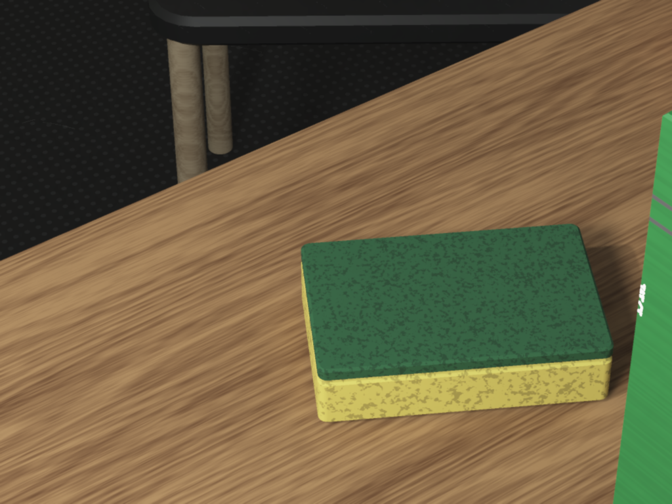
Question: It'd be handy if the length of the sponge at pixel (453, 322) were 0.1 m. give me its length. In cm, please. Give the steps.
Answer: Distance from the camera ≈ 77.2 cm
Opposite edges: (307, 333), (603, 309)
Apparent span = √((603 − 307)² + (333 − 309)²) = 297 px
Focal length ≈ 2040 px
Physical span = distance from the camera × apparent span ÷ focal length = 77.2 × 297 ÷ 2040 = 11.2 cm
